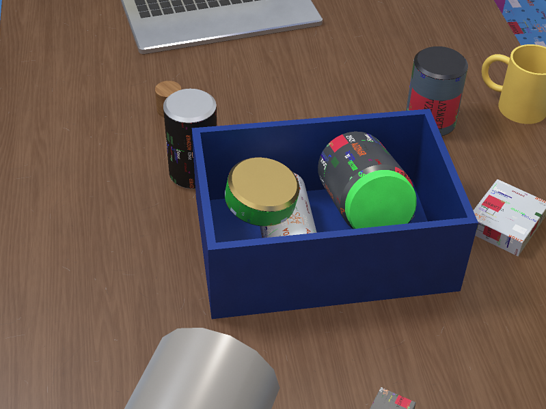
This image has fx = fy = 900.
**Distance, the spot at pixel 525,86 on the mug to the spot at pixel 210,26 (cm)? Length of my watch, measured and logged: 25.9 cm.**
50.3 cm.

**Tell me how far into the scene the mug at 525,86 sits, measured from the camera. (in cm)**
125.3 cm.

